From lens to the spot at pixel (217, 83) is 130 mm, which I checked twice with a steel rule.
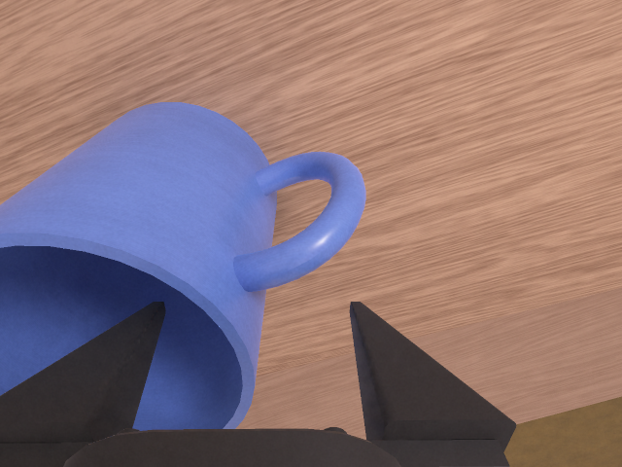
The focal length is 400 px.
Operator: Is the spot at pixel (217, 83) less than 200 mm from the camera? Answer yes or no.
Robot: yes
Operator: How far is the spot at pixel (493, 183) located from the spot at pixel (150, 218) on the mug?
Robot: 126 mm
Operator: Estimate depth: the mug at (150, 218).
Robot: 75 mm
